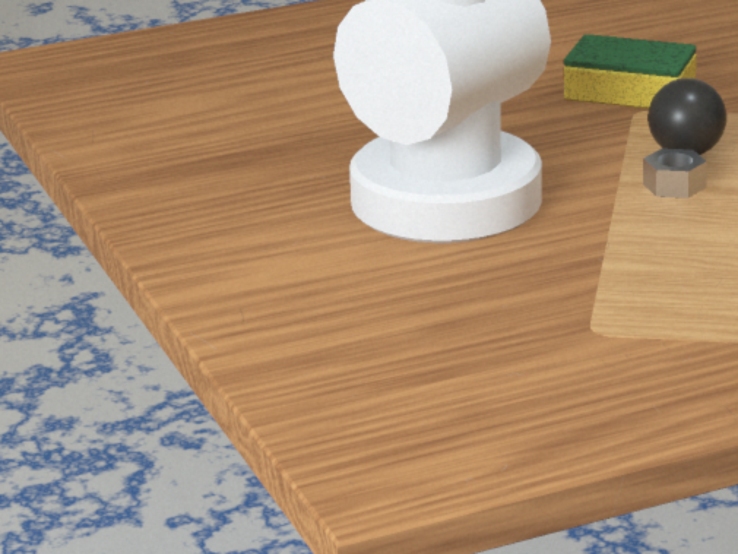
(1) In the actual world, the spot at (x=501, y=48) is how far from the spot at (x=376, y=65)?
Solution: 8 cm
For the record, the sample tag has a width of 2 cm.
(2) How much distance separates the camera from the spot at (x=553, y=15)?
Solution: 203 cm
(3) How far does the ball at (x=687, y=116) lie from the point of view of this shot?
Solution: 172 cm
